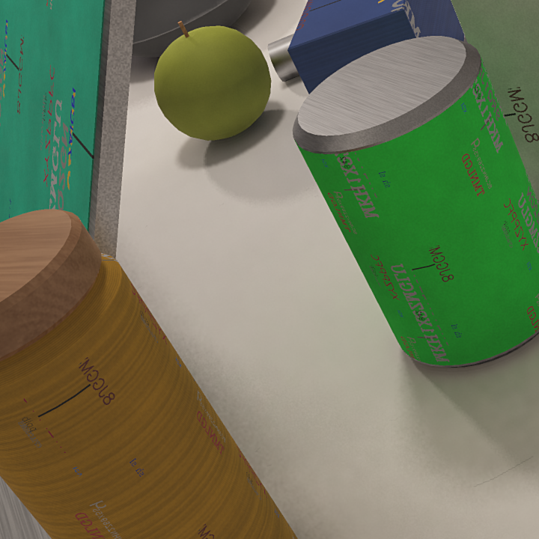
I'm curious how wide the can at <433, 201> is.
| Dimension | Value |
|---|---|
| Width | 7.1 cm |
7.1 cm.
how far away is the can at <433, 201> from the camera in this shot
Approximately 39.9 cm.
